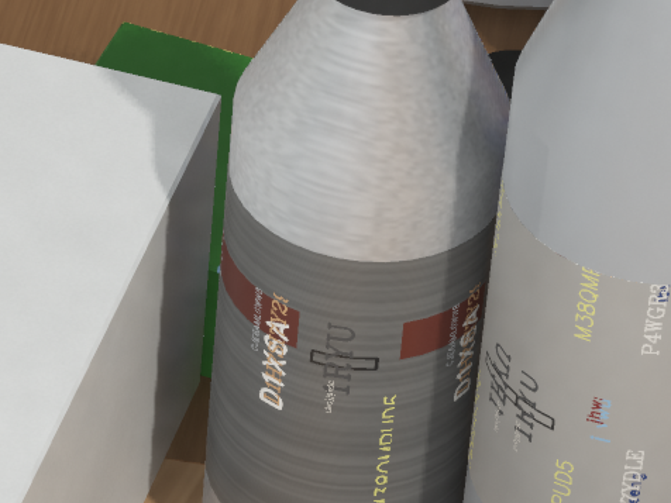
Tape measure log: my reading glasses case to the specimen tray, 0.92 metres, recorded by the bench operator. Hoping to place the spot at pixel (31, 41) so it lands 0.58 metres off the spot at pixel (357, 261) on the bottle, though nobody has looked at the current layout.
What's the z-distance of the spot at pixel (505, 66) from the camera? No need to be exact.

about 1.25 metres

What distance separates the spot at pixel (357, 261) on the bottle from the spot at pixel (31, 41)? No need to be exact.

about 0.22 metres

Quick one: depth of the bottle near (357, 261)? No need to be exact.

about 1.09 metres

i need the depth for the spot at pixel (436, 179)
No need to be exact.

about 1.08 metres

